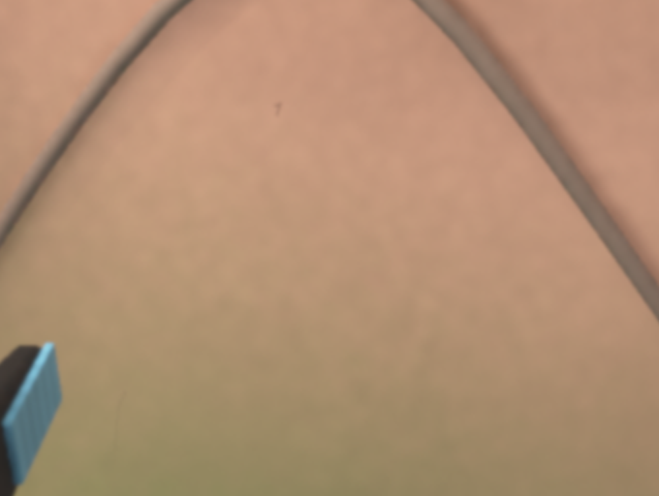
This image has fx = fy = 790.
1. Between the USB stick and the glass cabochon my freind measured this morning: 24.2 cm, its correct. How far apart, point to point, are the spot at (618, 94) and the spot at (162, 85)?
10.1 cm
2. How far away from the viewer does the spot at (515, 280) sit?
19.8 cm
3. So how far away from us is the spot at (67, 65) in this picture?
18 cm
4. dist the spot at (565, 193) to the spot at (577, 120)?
1.9 cm
